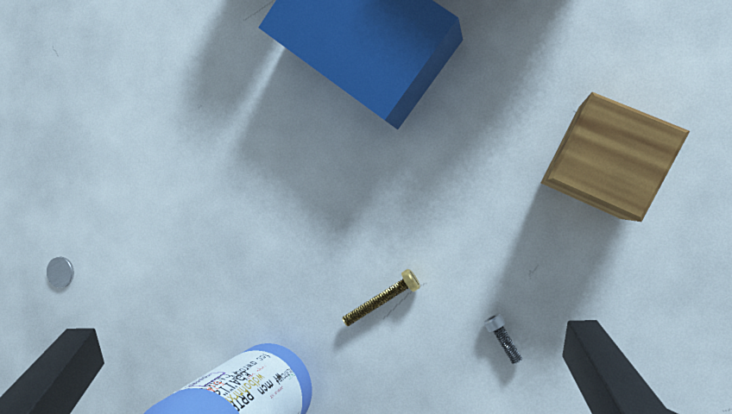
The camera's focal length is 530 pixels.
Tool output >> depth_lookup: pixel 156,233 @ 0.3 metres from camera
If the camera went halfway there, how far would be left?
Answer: 0.15 metres
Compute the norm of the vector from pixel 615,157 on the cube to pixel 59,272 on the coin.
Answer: about 0.304 metres
